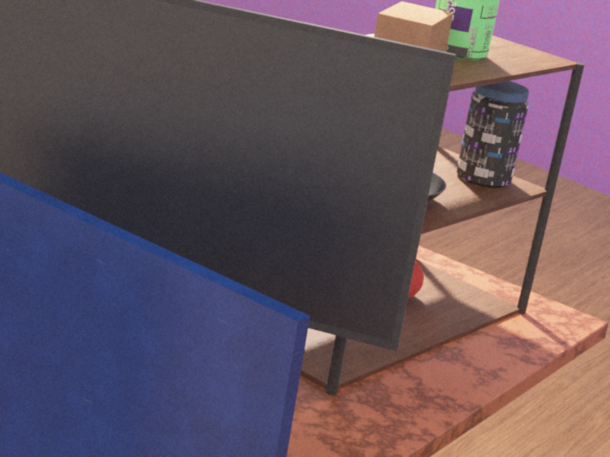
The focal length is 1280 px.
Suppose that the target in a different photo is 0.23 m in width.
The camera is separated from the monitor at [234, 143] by 1.55 m.
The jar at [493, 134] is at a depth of 1.9 m.
